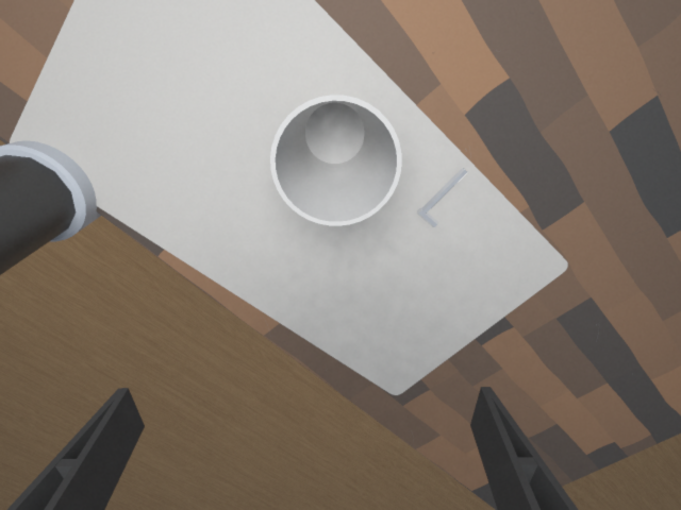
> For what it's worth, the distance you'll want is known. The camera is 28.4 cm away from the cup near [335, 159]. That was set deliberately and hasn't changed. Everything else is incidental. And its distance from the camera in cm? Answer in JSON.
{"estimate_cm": 28.4}
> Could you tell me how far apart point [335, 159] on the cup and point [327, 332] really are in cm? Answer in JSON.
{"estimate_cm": 17.1}
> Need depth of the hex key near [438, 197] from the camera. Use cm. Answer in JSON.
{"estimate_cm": 29.8}
